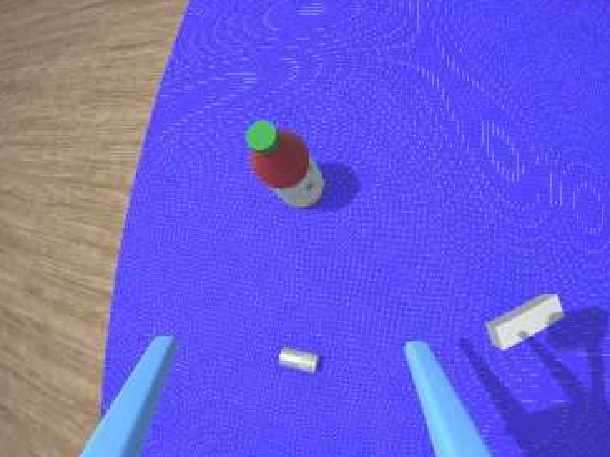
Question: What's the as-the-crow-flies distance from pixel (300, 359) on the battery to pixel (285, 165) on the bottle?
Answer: Approximately 0.265 m.

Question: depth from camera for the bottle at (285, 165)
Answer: 0.38 m.

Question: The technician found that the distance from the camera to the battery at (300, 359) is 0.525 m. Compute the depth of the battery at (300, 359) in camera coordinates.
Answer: Depth: 0.525 m.

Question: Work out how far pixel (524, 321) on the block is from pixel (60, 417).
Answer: I get 2.358 m.

